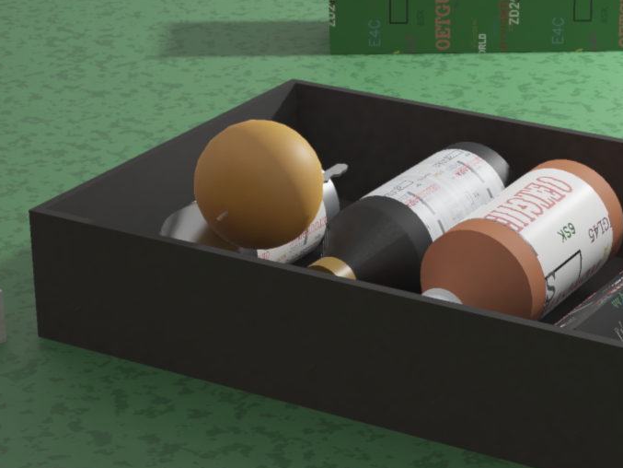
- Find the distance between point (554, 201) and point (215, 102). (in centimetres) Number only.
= 45.4
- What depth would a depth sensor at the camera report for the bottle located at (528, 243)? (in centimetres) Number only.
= 117.8
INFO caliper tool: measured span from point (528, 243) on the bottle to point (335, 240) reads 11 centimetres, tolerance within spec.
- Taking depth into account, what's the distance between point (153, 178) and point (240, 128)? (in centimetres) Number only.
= 10.9
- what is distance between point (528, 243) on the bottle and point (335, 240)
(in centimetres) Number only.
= 11
